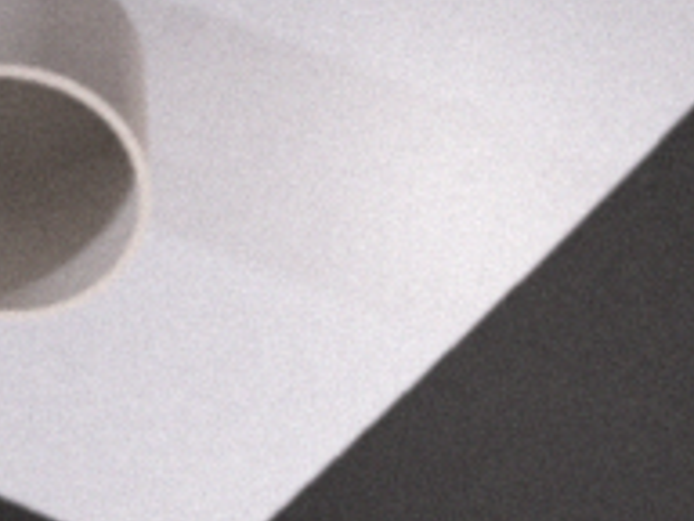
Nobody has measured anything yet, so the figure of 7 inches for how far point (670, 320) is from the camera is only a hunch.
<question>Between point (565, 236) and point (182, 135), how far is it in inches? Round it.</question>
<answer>6</answer>
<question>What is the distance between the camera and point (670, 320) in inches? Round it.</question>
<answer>17</answer>
